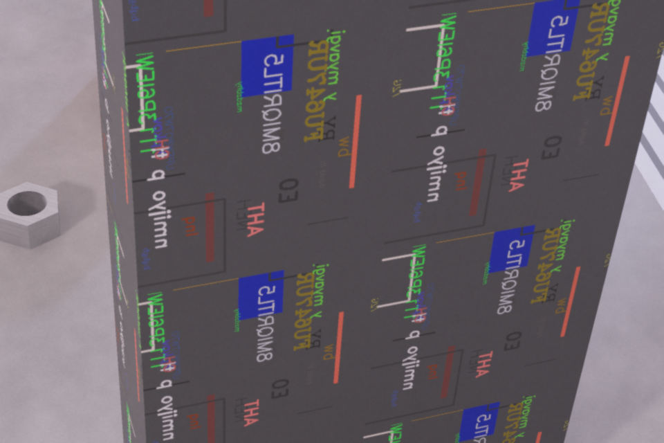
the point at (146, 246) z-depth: 44 cm
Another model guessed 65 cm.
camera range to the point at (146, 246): 44 cm
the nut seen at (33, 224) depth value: 71 cm
